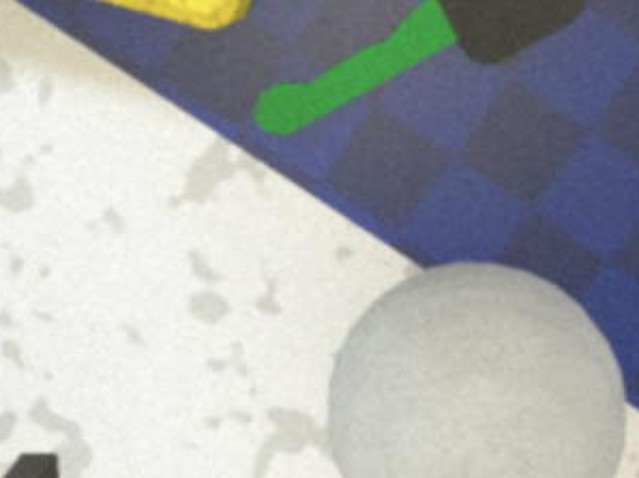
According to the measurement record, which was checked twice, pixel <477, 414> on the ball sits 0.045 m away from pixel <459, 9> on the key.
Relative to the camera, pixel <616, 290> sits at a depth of 0.125 m.
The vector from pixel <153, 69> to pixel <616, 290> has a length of 0.06 m.
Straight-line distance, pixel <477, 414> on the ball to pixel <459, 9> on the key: 0.045 m.
